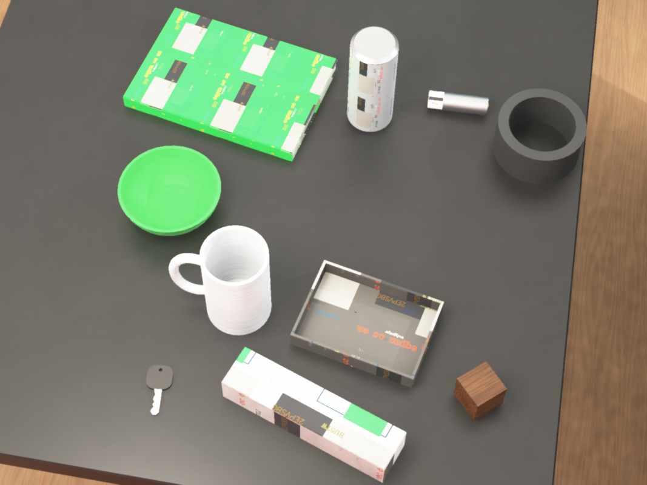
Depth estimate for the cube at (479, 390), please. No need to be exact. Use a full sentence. The camera depth at the cube at (479, 390) is 4 ft.
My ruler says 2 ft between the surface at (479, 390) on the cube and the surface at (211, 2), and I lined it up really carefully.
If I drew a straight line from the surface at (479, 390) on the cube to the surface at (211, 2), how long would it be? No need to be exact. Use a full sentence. A string stretched from the surface at (479, 390) on the cube to the surface at (211, 2) would measure 2 ft.
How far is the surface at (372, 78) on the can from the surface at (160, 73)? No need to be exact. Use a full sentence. As the crow flies, the surface at (372, 78) on the can to the surface at (160, 73) is 1 ft.
